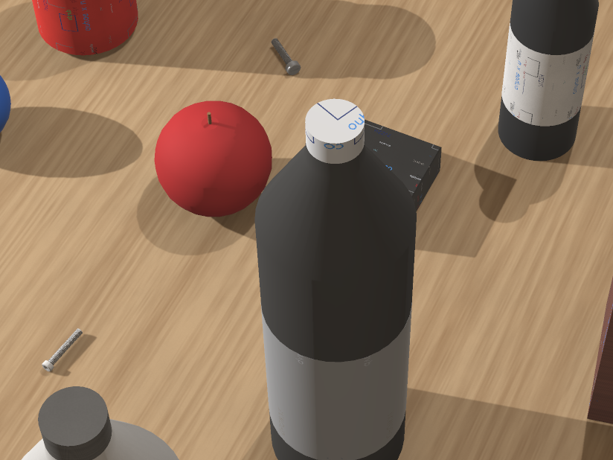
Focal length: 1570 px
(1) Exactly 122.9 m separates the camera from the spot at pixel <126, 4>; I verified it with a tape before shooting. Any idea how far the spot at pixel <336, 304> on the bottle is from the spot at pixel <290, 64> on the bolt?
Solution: 42 centimeters
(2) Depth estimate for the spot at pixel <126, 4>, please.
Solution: About 122.9 centimeters, going by the photo. Is 122.9 m a typo?
